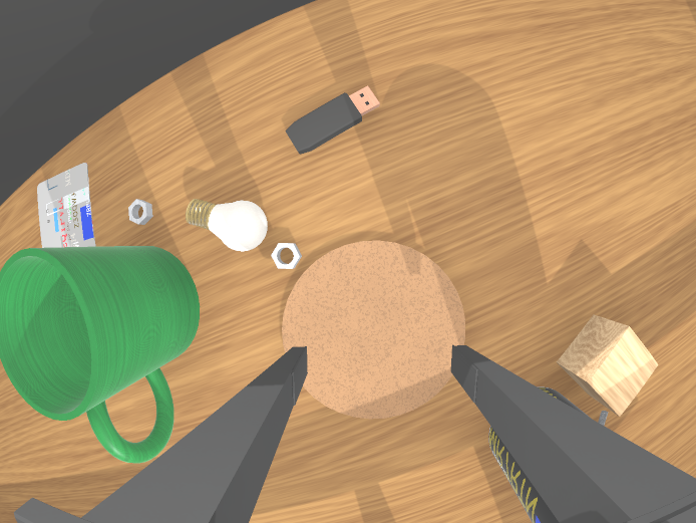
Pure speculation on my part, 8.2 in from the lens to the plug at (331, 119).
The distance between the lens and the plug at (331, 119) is 7.1 in.
